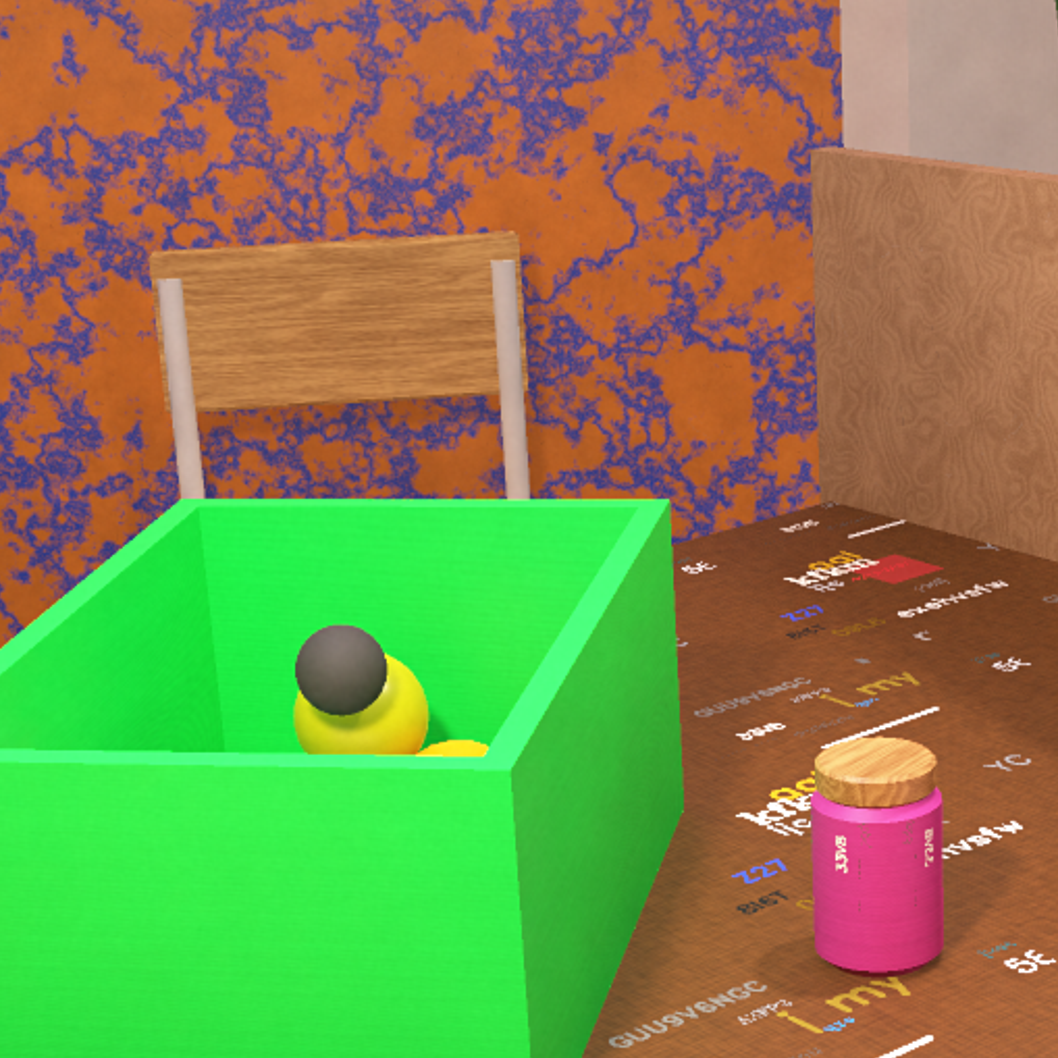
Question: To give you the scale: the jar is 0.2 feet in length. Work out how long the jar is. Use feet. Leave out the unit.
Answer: 0.2

